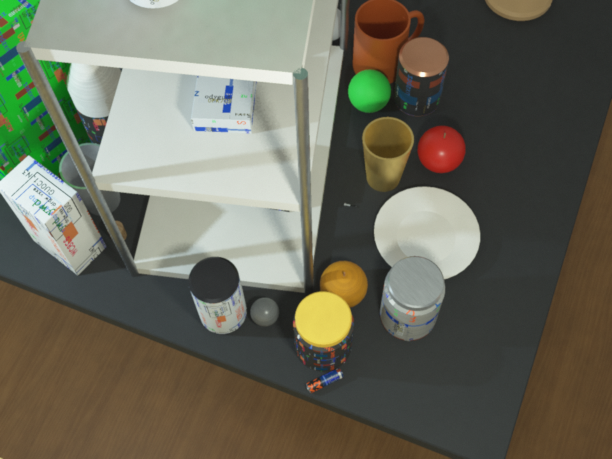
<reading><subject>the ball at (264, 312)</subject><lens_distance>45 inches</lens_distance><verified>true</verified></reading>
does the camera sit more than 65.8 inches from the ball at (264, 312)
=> no
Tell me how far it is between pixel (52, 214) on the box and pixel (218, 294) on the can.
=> 9.3 inches
